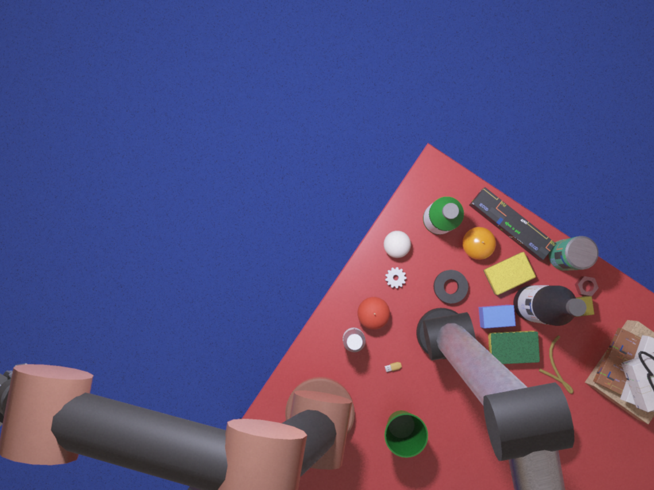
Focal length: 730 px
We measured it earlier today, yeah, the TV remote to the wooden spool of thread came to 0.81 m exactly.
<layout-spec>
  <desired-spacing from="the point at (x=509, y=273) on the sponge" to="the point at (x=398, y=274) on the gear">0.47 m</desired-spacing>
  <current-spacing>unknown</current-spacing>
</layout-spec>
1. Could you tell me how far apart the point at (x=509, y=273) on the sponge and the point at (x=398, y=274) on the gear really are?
0.23 m.
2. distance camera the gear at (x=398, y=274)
1.54 m.
